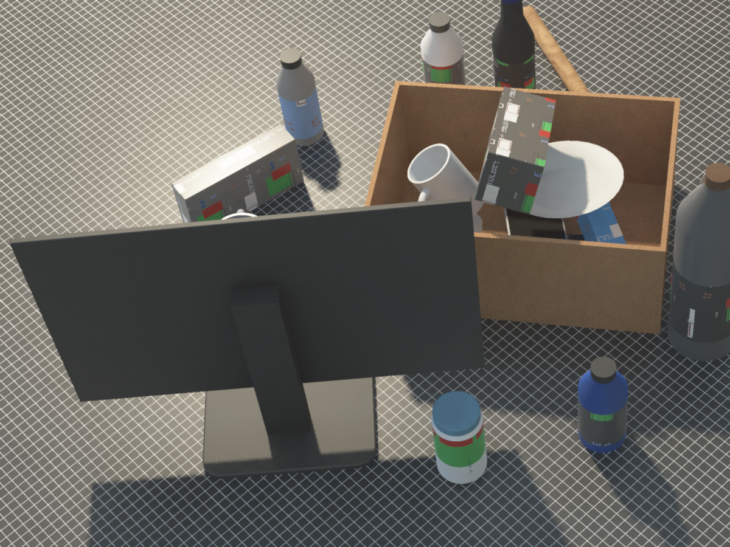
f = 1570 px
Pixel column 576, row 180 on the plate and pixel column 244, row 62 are 0.63 m apart.
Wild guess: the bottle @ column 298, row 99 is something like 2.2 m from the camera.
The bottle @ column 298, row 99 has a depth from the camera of 2.23 m.
